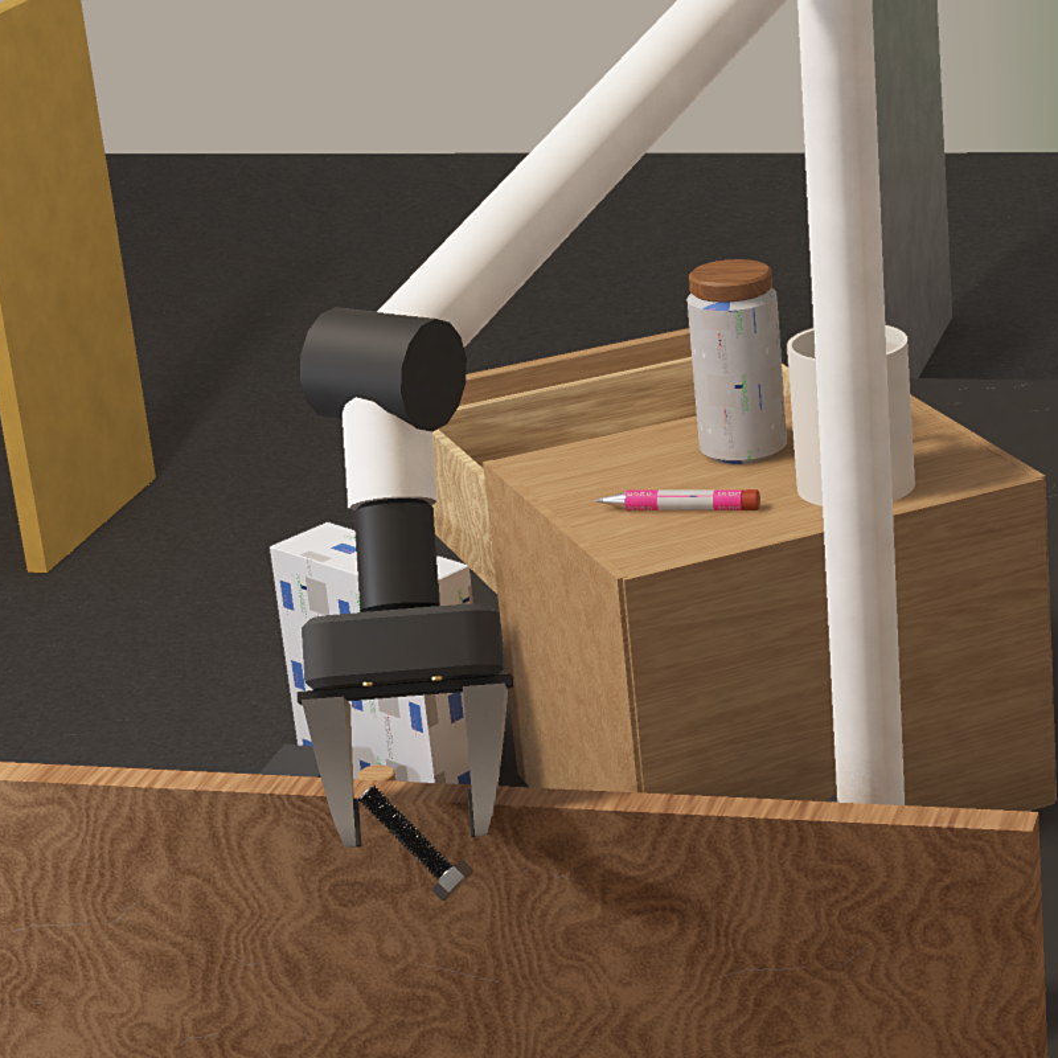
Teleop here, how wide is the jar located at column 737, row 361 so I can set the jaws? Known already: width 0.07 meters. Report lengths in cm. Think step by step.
Physical size = 7.0 cm (from the question)
Answer: 7.0 cm
